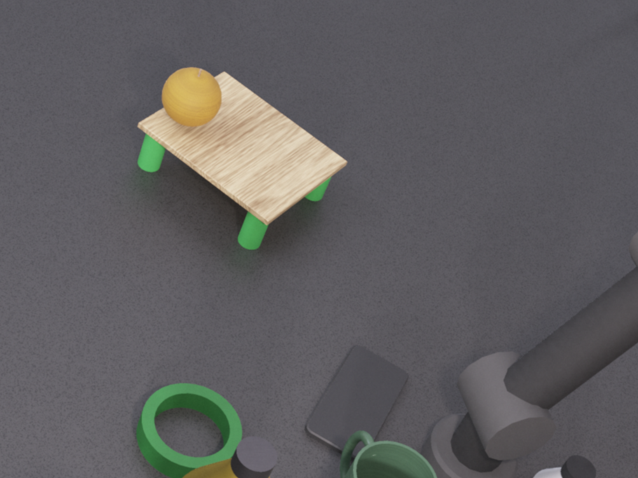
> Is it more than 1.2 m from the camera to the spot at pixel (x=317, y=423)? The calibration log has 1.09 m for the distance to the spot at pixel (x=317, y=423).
No.
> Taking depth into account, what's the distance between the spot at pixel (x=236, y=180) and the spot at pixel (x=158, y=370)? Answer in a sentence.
The segment joining the spot at pixel (x=236, y=180) and the spot at pixel (x=158, y=370) has a length of 0.2 m.
